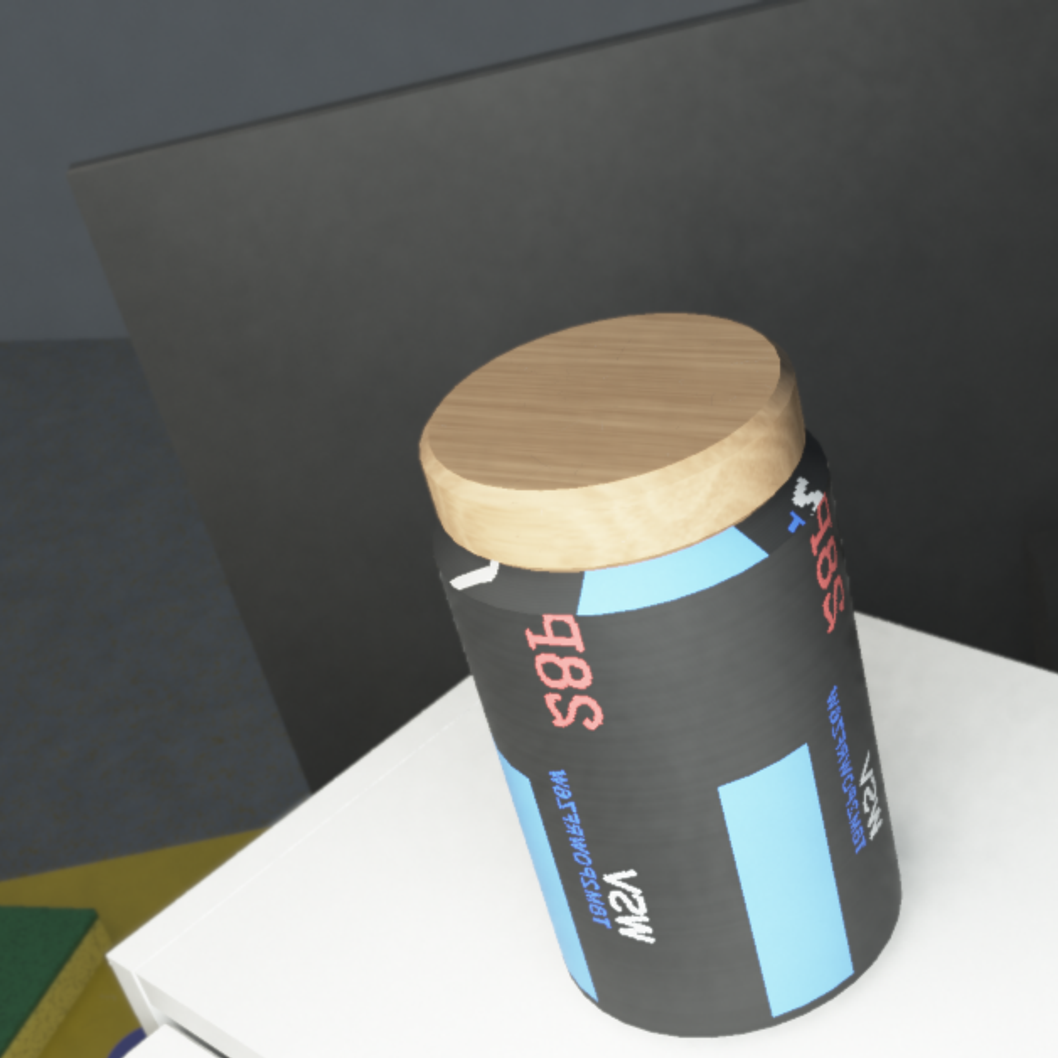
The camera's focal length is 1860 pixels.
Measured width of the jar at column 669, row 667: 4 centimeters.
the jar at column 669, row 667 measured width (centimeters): 4
